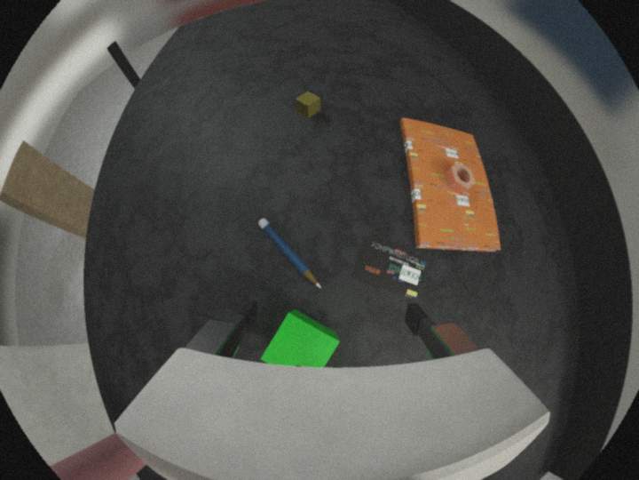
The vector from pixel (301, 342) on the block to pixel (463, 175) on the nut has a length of 12 inches.
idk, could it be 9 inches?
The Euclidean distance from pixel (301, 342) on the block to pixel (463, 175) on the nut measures 12 inches.
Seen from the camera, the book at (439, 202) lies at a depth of 10 inches.
